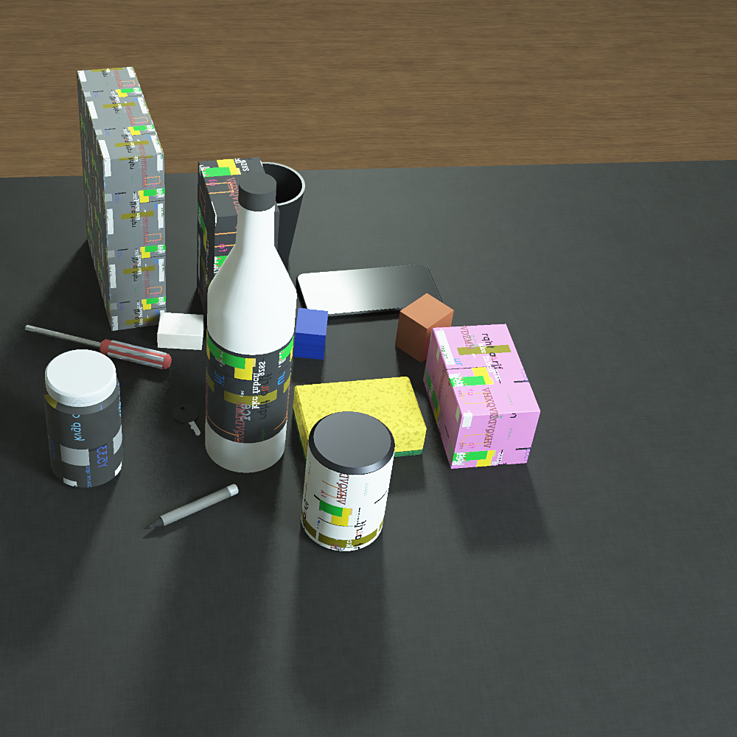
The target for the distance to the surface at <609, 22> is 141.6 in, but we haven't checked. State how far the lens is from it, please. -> About 147.8 in
